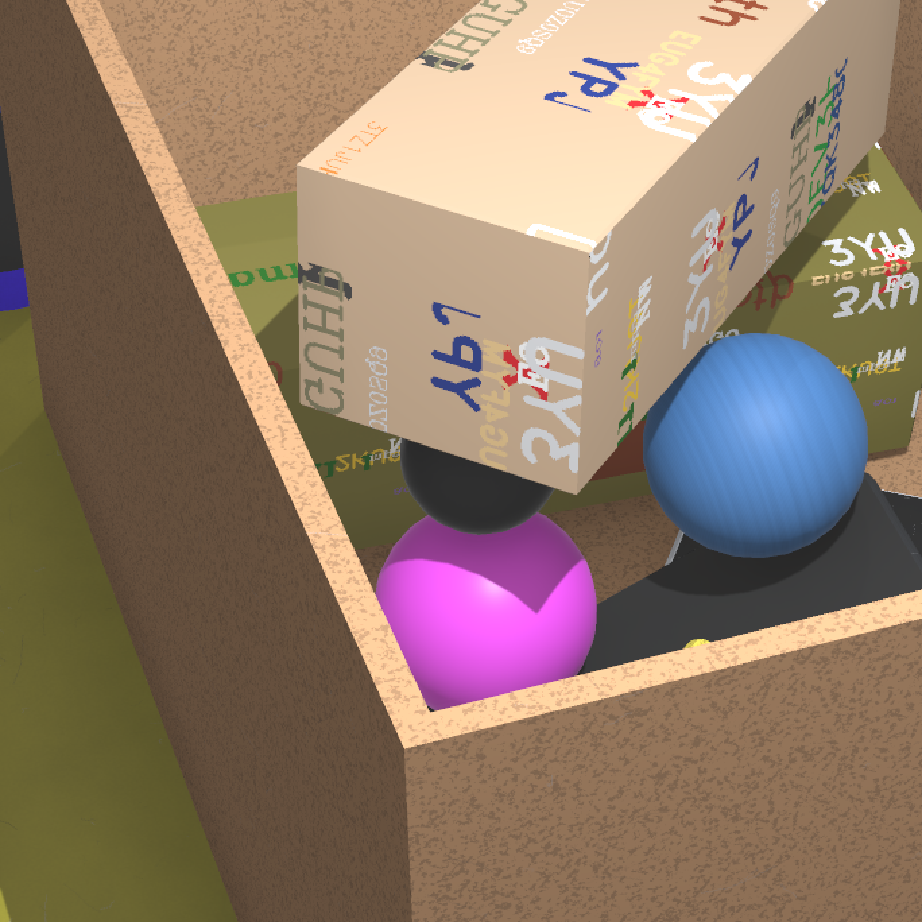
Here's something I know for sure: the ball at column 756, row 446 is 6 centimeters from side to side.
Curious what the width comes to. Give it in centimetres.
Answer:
No need to estimate: it's 6 centimeters.
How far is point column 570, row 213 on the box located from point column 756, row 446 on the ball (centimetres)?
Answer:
Straight line: 11 centimeters.
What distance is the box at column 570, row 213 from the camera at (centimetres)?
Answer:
It's 77 centimeters away.
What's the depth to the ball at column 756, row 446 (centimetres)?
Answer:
85 centimeters.
